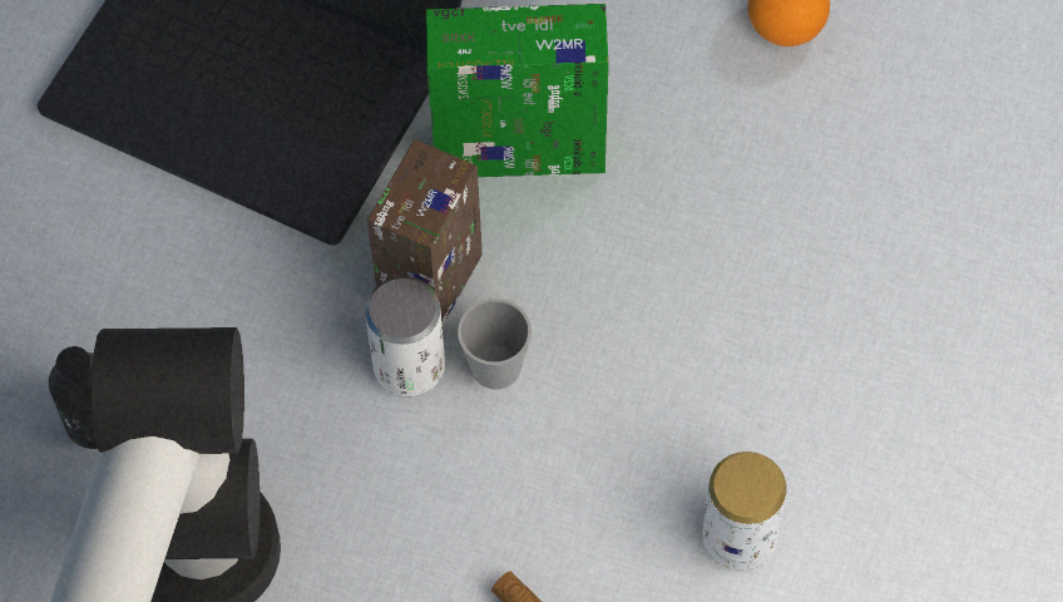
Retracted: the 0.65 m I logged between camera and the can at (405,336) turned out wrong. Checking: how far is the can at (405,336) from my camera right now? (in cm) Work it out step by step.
Physical size ≈ 6.5 cm
Edges: (369, 341), (442, 331)
Size in pixels = sqrt((442 - 369)^2 + (341 - 331)^2) = 74 px
Focal length ≈ 2750 px
Depth = focal length * physical size / size in pixels = 2750 * 6.5 / 74 = 241.6 cm
